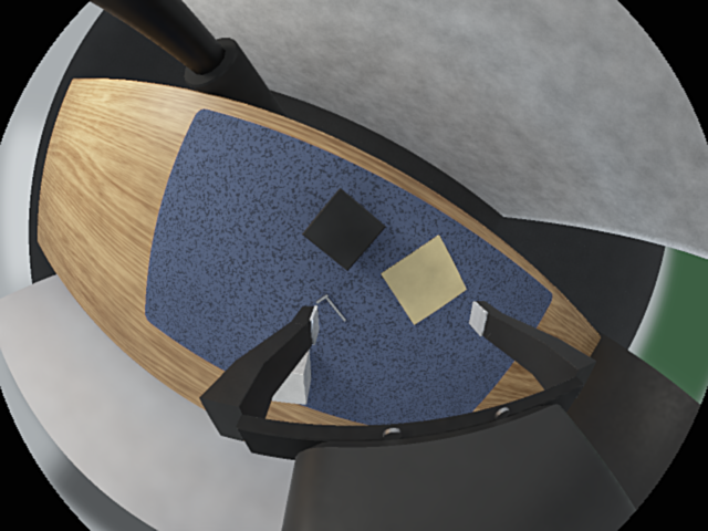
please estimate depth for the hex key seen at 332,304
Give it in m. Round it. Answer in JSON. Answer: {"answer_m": 0.28}
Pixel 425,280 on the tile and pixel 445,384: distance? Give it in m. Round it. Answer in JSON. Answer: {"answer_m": 0.2}
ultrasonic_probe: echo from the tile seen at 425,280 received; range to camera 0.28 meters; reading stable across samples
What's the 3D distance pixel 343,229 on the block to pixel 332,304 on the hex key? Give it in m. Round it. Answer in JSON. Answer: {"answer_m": 0.11}
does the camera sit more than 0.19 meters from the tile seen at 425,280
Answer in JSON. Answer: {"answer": true}
